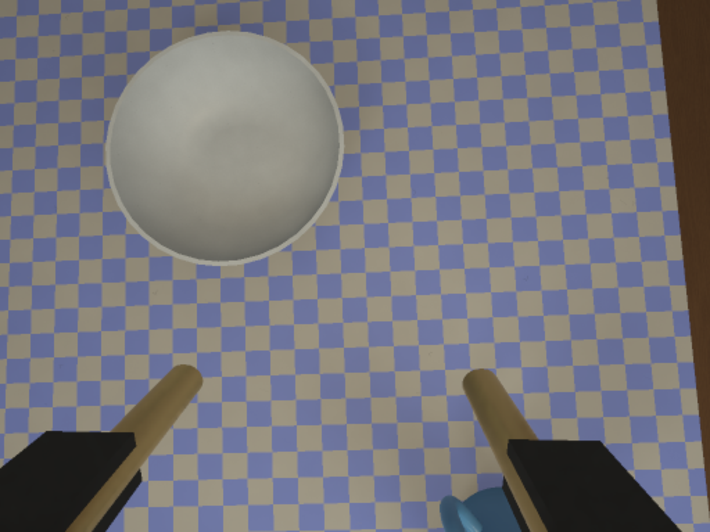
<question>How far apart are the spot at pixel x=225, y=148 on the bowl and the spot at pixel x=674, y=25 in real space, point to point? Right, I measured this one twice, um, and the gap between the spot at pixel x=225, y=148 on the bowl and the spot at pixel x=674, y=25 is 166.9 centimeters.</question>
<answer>166.9 centimeters</answer>
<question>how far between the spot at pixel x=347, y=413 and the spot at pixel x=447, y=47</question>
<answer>27.8 centimeters</answer>
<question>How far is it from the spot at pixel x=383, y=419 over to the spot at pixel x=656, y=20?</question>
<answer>35.3 centimeters</answer>
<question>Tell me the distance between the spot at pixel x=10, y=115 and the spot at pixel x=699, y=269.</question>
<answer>163 centimeters</answer>
